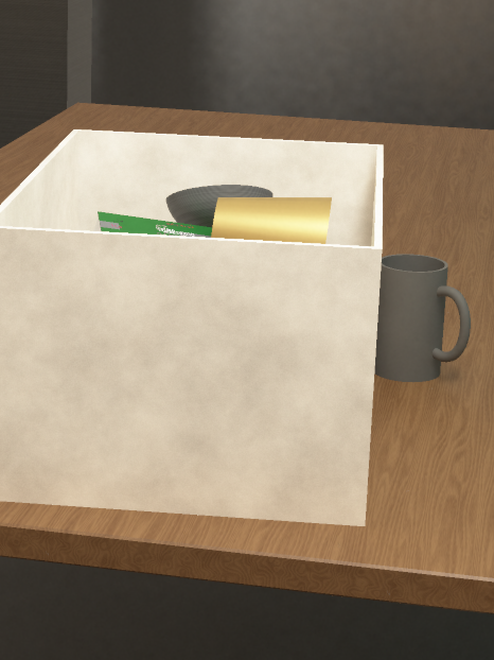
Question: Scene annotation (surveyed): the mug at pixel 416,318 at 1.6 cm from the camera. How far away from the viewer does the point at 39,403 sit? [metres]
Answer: About 1.3 m.

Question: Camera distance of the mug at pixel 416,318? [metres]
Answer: About 1.6 m, going by the photo. Is 1.6 cm a typo?

